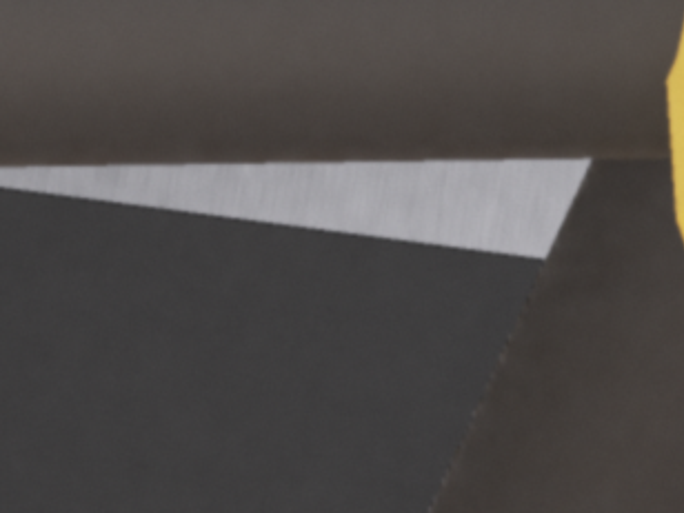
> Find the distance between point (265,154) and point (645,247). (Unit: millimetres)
81 millimeters
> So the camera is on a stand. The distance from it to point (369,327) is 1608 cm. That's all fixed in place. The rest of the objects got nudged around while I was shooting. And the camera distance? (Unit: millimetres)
About 1608 millimeters, going by the photo. Is 1608 cm a typo?
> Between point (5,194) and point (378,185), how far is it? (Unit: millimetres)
894 millimeters
